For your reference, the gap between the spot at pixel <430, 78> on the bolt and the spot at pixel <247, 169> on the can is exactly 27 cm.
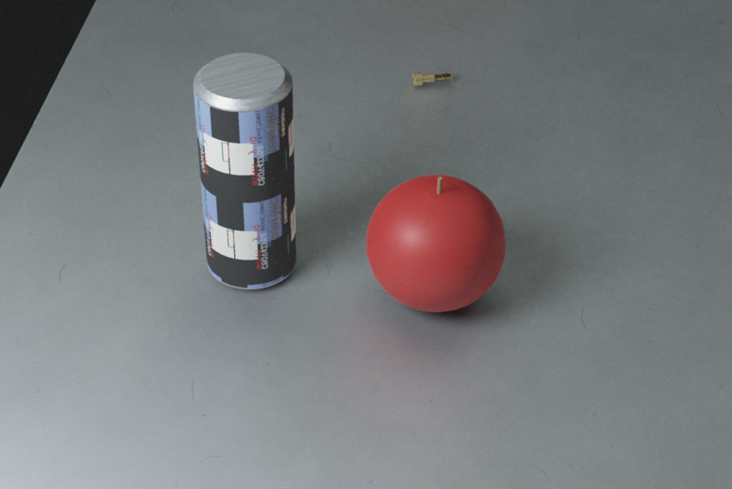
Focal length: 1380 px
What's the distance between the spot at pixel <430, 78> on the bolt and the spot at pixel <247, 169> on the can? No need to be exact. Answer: 27 cm
